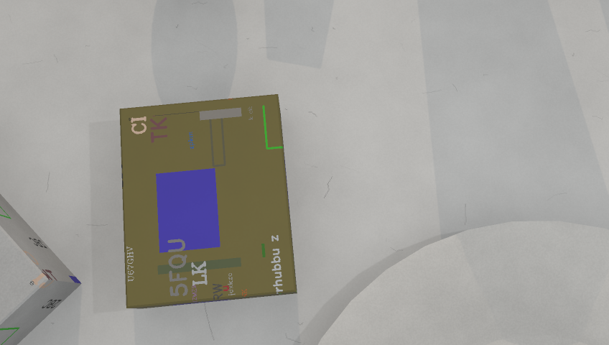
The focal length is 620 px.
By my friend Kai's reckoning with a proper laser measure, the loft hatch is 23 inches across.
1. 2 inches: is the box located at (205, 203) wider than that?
yes
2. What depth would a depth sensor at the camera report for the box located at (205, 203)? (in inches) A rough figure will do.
The camera is 11 inches from the box located at (205, 203).
